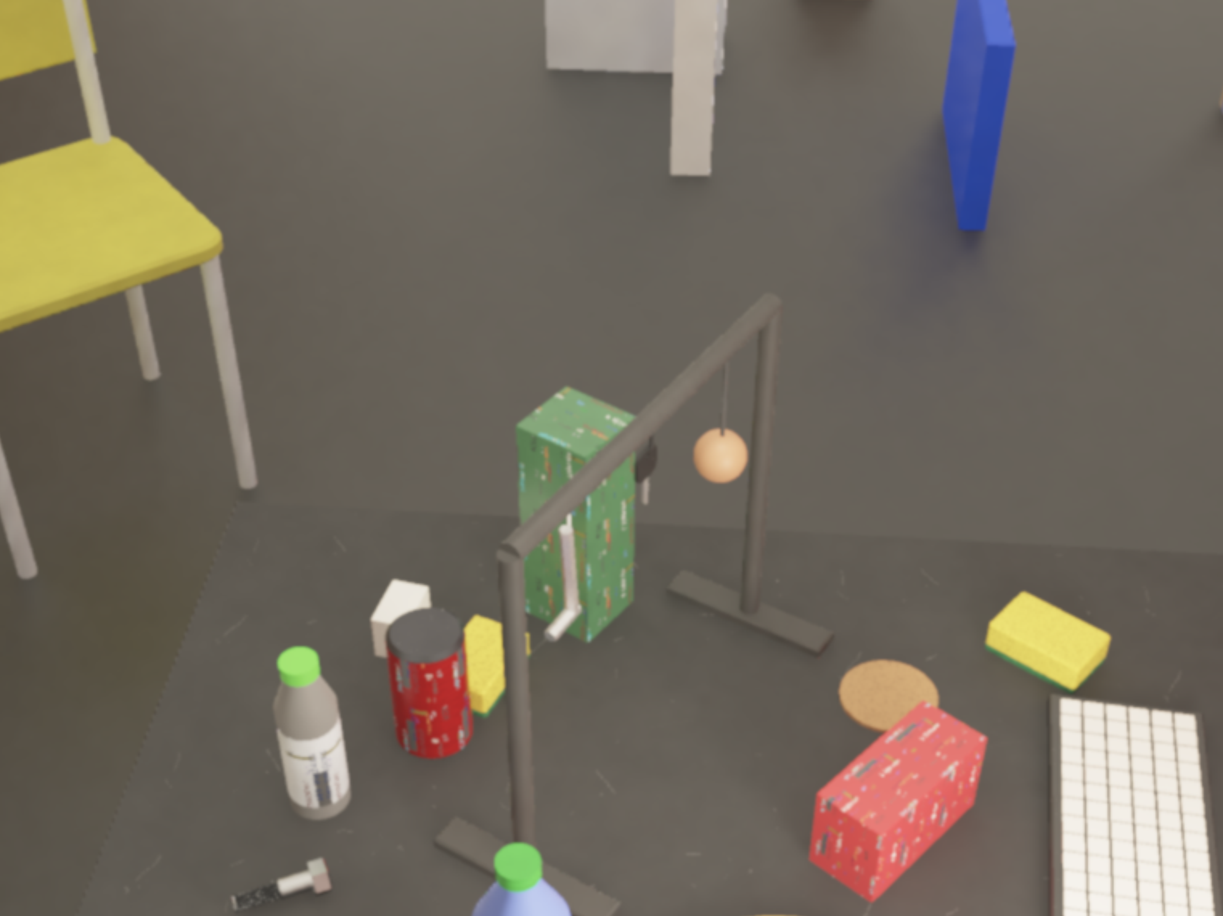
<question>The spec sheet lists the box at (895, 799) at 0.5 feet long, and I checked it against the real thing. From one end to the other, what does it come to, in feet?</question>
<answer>0.5 feet</answer>
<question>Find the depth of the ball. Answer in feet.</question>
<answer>4.3 feet</answer>
